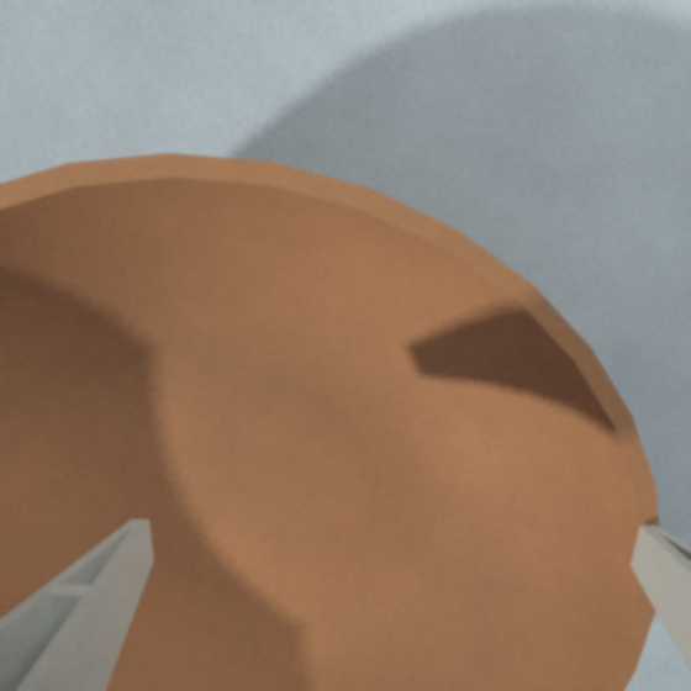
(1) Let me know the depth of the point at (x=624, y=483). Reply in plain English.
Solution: Along the camera's viewing axis, the point at (x=624, y=483) is 90 millimetres out.
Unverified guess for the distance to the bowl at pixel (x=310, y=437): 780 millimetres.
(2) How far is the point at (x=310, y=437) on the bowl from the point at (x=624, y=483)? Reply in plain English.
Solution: The direct distance between the point at (x=310, y=437) on the bowl and the point at (x=624, y=483) works out to 64 millimetres.
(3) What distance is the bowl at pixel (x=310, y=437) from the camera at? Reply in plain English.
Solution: The bowl at pixel (x=310, y=437) has a depth from the camera of 125 millimetres.
